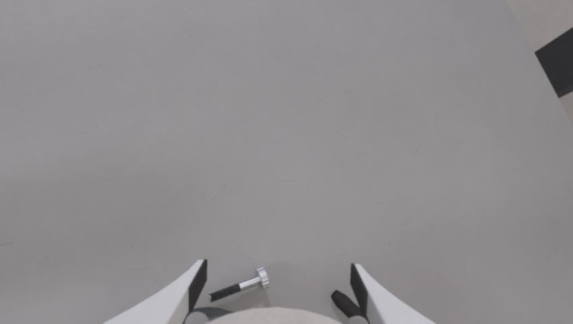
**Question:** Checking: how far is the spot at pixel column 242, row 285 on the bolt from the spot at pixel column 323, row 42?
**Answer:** 22.4 cm

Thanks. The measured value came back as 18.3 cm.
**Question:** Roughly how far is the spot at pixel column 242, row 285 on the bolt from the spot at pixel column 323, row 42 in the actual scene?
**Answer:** 18.3 cm

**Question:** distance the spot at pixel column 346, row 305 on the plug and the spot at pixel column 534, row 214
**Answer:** 17.8 cm

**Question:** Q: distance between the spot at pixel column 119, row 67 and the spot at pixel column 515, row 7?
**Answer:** 170.2 cm

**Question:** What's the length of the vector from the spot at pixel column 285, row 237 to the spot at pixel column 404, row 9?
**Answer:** 22.6 cm

